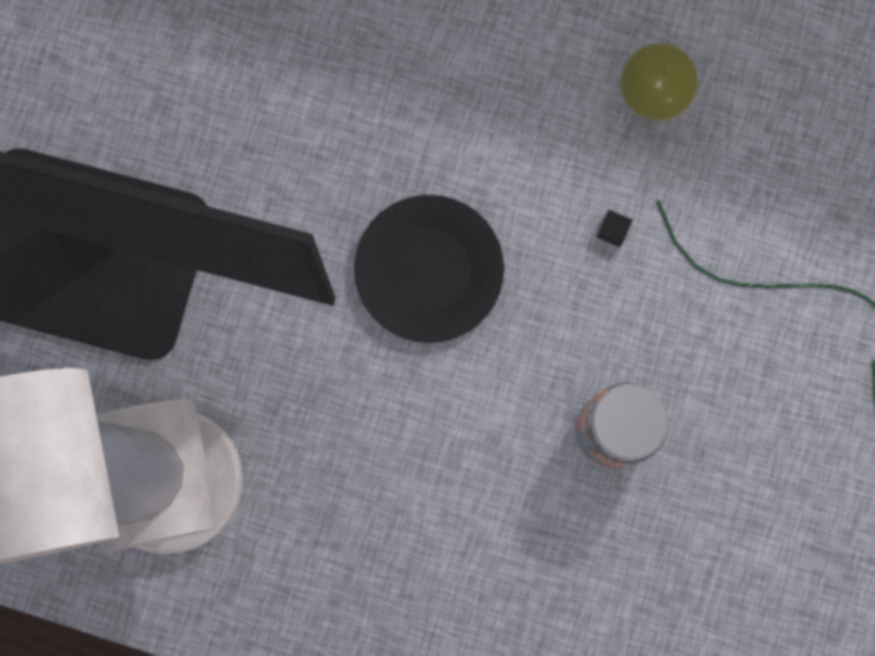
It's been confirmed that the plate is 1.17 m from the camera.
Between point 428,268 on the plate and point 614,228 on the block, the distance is 0.14 m.
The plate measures 0.11 m across.
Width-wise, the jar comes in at 0.05 m.
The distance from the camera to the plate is 1.17 m.
